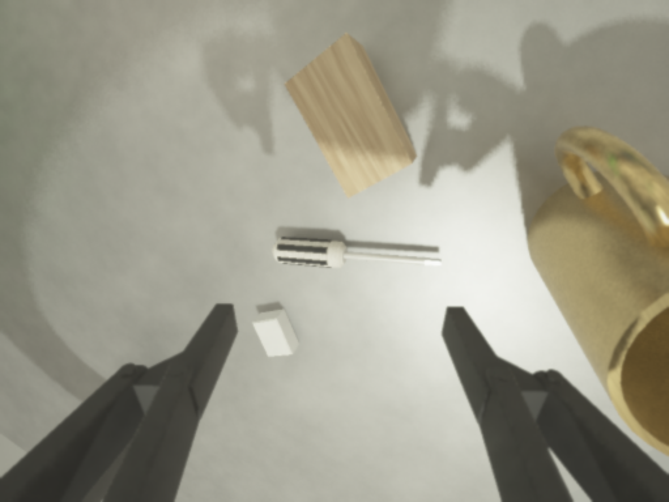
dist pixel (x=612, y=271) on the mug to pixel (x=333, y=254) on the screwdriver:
14.3 cm
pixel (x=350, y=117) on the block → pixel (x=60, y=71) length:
24.8 cm
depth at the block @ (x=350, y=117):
16.3 cm
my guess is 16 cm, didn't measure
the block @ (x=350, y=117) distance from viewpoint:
16.3 cm
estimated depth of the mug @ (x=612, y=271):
10.4 cm
